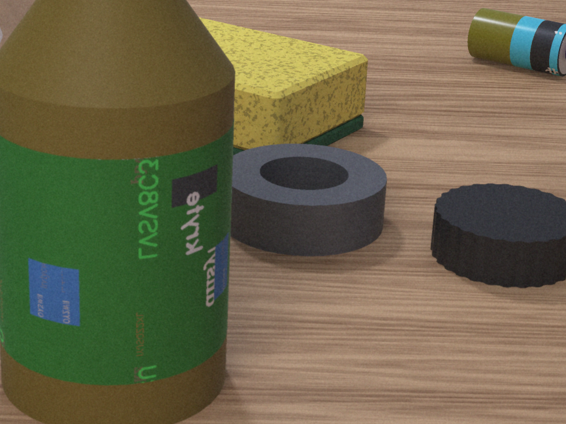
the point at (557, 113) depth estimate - 596 mm
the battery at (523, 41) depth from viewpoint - 644 mm
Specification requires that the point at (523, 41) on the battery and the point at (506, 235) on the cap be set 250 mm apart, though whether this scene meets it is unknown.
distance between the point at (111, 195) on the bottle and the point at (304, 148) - 182 mm
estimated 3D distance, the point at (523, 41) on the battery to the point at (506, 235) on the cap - 242 mm
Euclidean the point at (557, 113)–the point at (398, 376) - 260 mm
